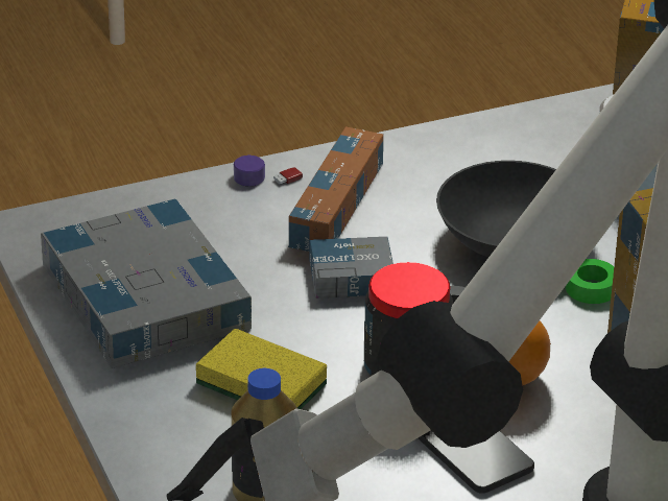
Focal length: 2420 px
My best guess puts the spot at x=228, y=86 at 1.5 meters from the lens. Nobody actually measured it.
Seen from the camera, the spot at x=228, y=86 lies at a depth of 4.2 meters.
